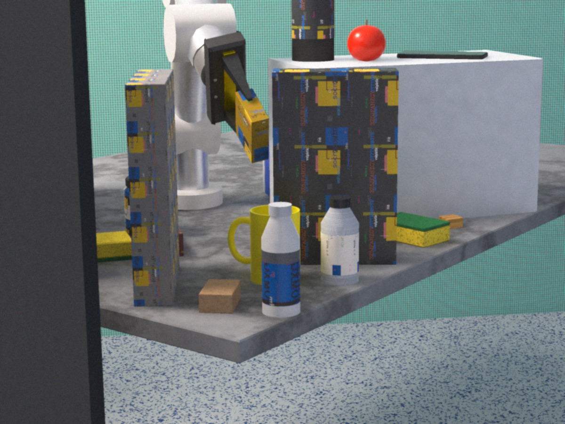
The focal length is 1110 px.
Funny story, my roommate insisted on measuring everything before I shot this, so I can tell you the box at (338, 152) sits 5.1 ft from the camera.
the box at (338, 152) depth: 5.1 ft.
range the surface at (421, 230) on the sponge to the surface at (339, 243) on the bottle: 0.8 ft.
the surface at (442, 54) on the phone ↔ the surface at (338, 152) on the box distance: 1.3 ft.
